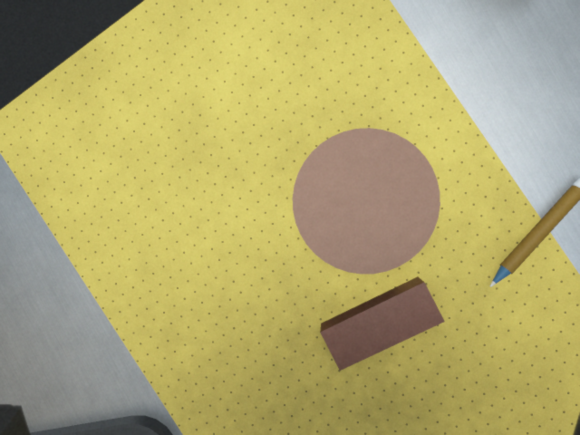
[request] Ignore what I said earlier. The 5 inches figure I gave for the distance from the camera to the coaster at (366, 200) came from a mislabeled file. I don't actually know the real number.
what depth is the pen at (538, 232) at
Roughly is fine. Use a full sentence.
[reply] The depth of the pen at (538, 232) is 11 inches.
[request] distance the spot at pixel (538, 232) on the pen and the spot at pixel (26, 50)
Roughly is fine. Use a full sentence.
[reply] The vector from the spot at pixel (538, 232) on the pen to the spot at pixel (26, 50) has a length of 56 inches.
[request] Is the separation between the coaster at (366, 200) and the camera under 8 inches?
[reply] no
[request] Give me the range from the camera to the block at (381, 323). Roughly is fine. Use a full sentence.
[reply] The camera depth at the block at (381, 323) is 11 inches.
